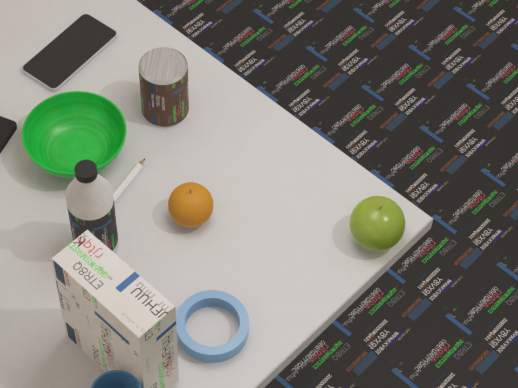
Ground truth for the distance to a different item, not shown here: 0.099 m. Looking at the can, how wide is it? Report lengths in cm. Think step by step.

Depth ~ 186.1 cm
Edge pixels: (139, 87), (187, 86)
Apparent size = sqrt((187 - 139)**2 + (87 - 86)**2) = 48 px
Focal length ~ 1240 px
True size = depth * apparent size / focal length = 186.1 * 48 / 1240 = 7.2 cm
